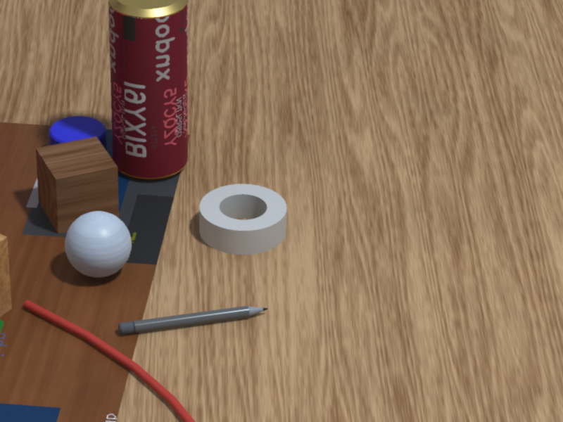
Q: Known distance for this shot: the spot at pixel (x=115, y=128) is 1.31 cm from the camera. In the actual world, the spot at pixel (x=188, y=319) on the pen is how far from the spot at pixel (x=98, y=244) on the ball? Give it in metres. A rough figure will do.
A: 0.08 m.
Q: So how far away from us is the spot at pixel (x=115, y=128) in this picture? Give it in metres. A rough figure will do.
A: That 1.31 cm doesn't fit this picture. I'd estimate 1.31 m.
